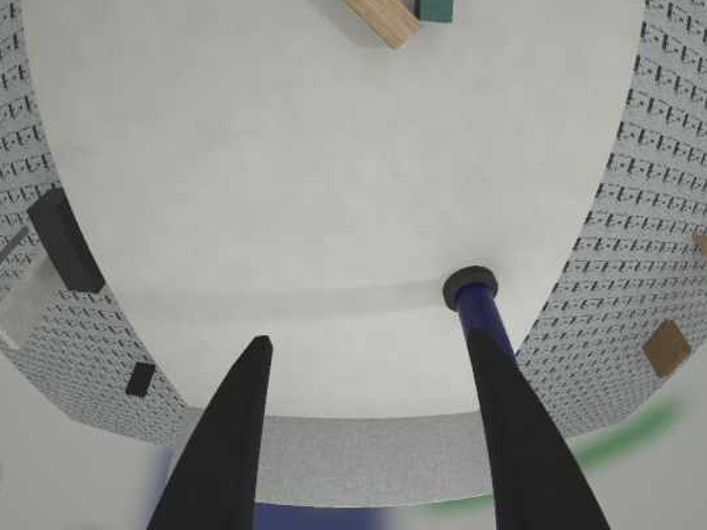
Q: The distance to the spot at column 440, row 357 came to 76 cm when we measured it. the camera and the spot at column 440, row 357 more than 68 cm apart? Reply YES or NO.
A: YES
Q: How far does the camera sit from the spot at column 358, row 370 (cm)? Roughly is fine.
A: 79
